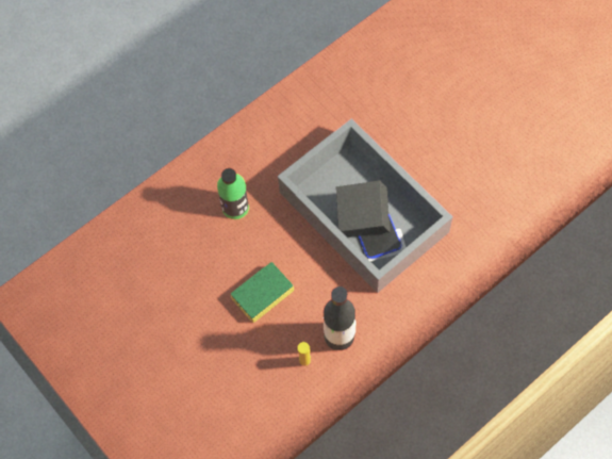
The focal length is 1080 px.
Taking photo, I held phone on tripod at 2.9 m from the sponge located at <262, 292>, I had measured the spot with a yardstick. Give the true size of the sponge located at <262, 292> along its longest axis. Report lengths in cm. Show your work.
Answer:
Distance ≈ 290.0 cm, as given
Edge pixels: (241, 308), (283, 274)
Size in pixels = √((283 − 241)² + (308 − 274)²) = 54 px
True size = distance × size in pixels / focal length = 290.0 × 54 / 1080 = 14.5 cm
